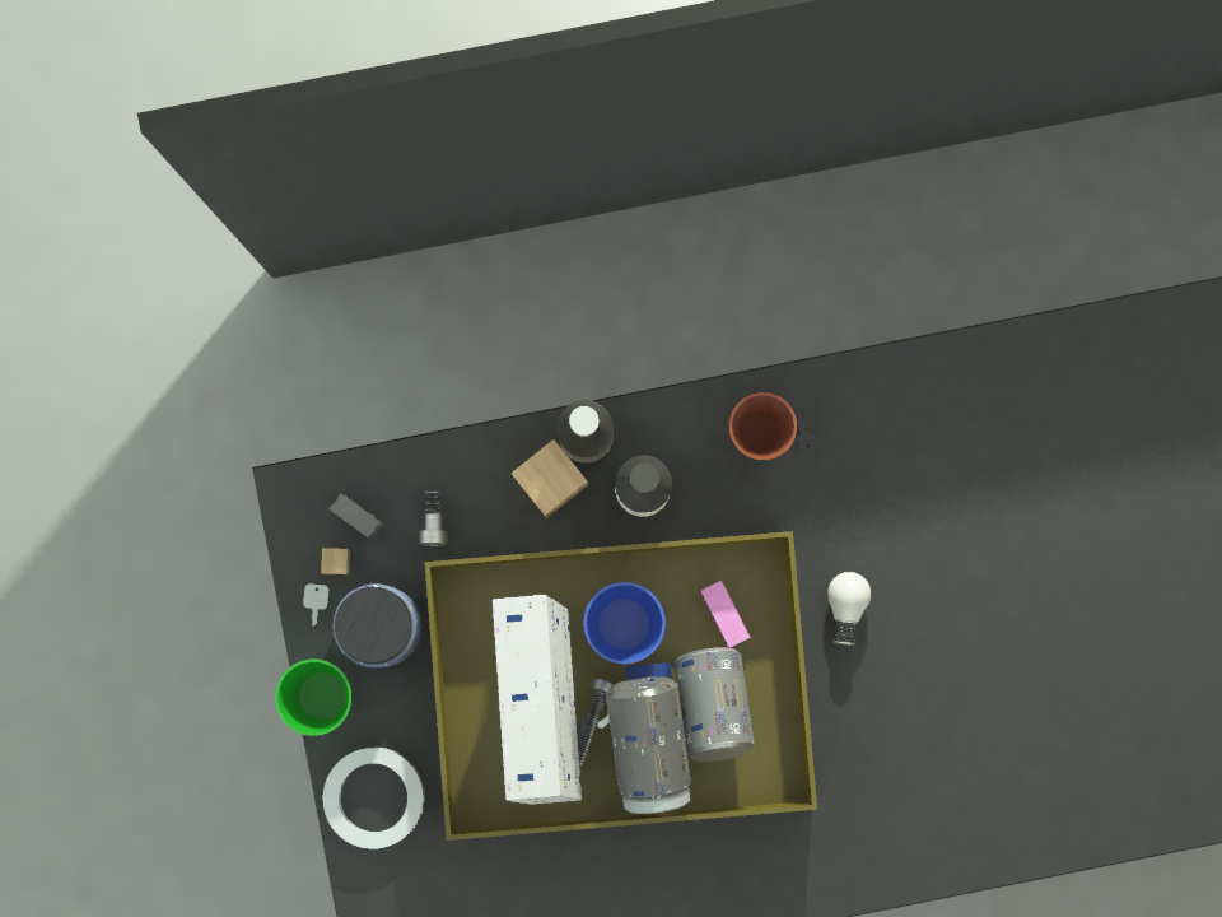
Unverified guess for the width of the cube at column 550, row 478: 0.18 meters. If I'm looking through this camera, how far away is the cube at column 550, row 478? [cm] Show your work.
Actual size ≈ 6.0 cm
Edge pixels: (528, 495), (571, 461)
Apparent size = sqrt((571 - 528)^2 + (495 - 461)^2) = 55 px
Focal length ≈ 2740 px
Depth = focal length * actual size / apparent size = 2740 * 6.0 / 55 = 298.9 cm
